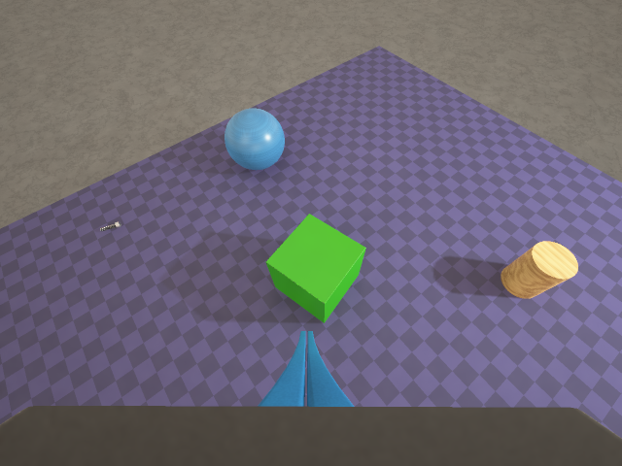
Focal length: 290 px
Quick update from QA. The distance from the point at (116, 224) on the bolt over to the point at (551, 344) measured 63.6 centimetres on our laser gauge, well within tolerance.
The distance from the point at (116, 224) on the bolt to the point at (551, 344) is 63.6 centimetres.
